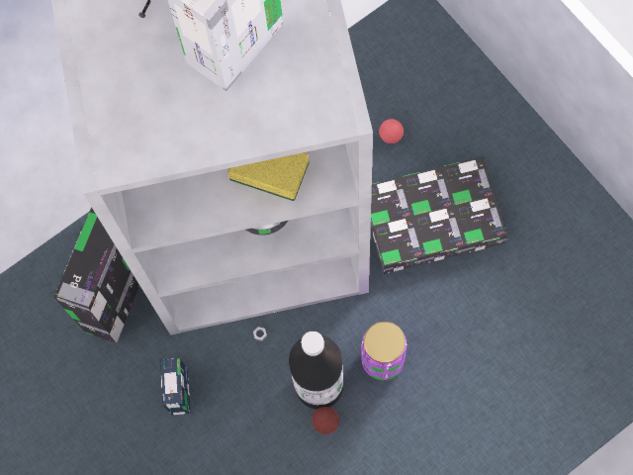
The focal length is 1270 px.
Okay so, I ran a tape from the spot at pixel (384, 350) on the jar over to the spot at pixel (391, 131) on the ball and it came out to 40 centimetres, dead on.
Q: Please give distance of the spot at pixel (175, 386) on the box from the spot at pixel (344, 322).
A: 30 centimetres.
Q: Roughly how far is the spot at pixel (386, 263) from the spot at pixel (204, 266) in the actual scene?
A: 33 centimetres.
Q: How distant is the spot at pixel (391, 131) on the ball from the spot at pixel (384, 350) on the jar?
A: 40 centimetres.
